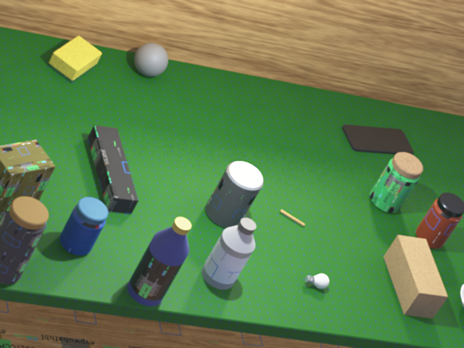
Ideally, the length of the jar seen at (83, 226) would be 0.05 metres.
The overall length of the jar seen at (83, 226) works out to 0.1 metres.
